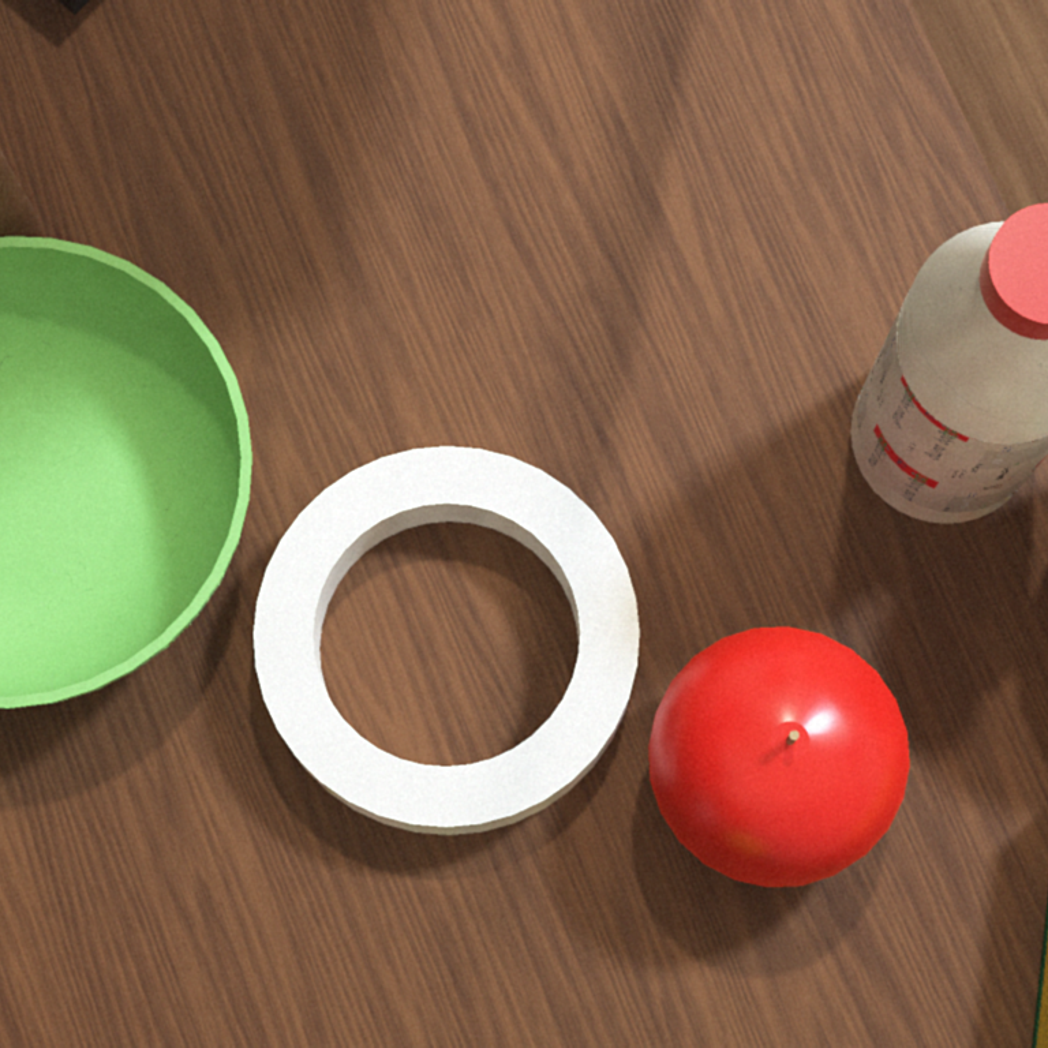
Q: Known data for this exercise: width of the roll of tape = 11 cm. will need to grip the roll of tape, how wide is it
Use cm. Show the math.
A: Physical span = 11.0 cm (given)
No estimate is needed, so the answer is 11.0 cm.
